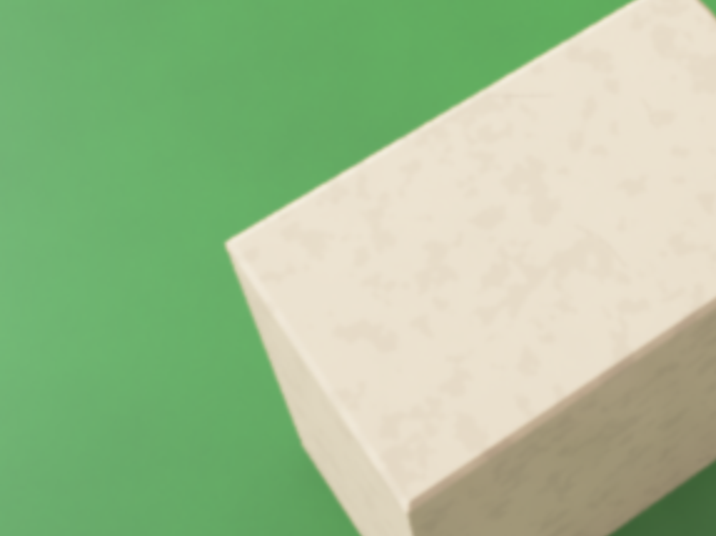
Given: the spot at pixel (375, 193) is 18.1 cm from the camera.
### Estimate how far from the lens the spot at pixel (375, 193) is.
18.1 cm

